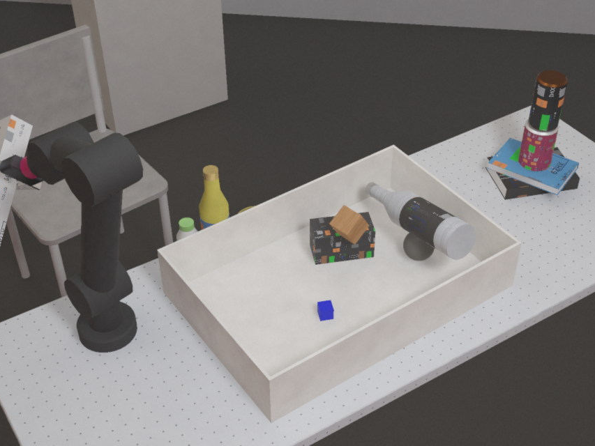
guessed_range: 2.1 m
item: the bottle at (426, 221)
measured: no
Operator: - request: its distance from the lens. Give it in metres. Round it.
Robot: 1.8
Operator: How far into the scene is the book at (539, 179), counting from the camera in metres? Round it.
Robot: 2.1
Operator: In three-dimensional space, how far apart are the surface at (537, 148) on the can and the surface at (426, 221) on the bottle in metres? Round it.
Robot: 0.4
